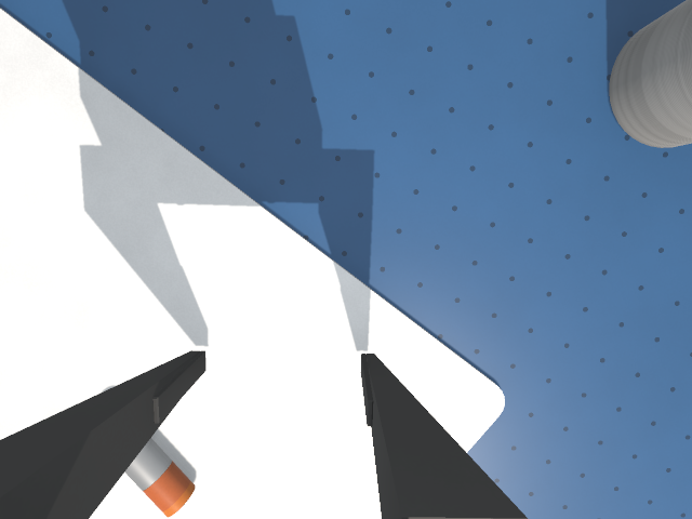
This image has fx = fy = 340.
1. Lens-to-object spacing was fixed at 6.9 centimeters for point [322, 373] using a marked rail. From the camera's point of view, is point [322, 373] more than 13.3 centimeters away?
nope
